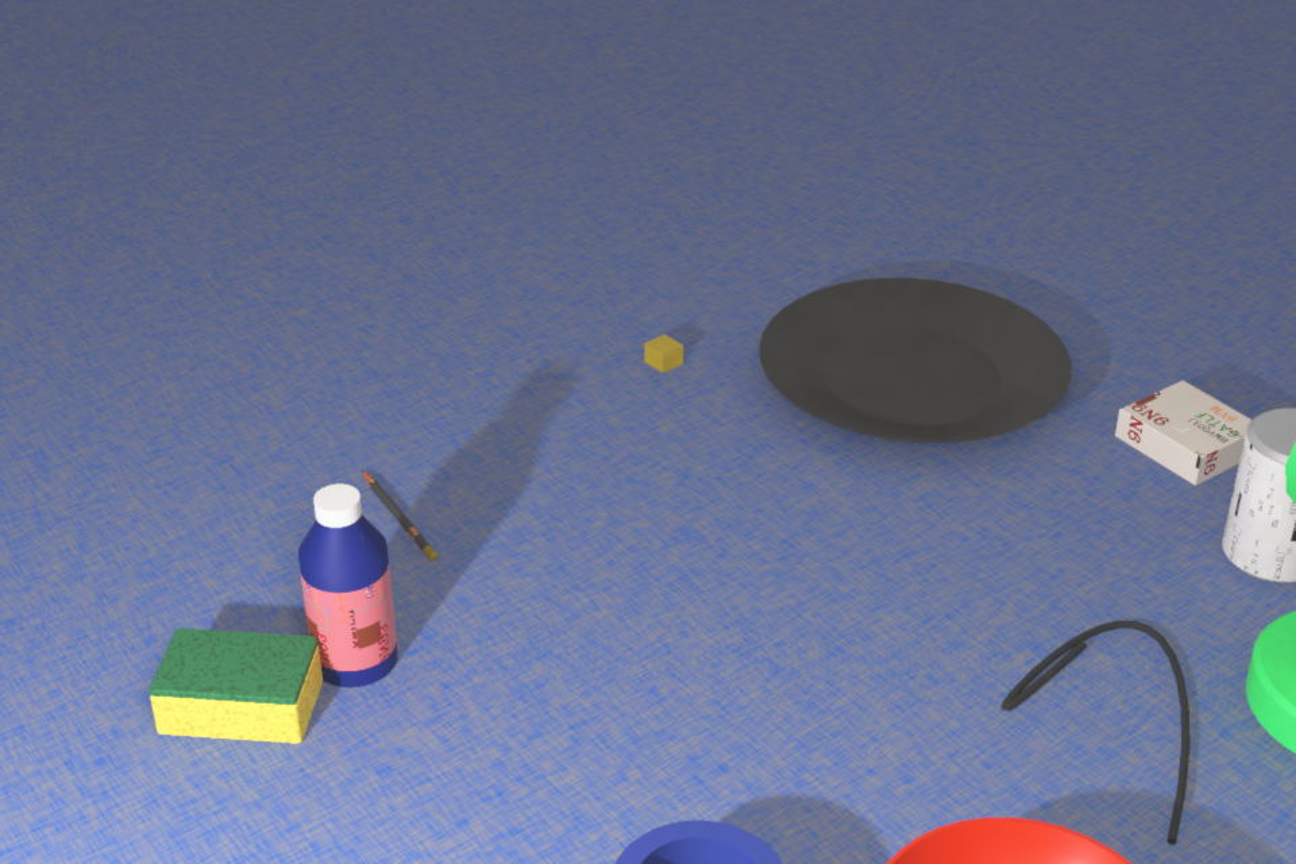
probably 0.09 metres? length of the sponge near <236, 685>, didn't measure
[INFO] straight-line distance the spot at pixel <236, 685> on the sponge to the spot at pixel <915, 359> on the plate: 0.68 metres.
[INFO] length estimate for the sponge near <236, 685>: 0.11 metres.
